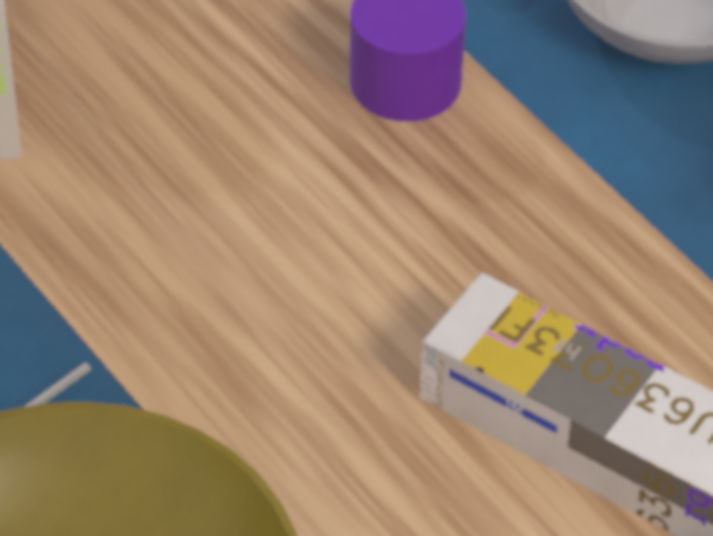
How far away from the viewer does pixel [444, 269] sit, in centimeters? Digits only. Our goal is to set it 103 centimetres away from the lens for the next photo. 102.8
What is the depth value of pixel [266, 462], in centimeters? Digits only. 96.7
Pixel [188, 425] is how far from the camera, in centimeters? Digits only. 94.1
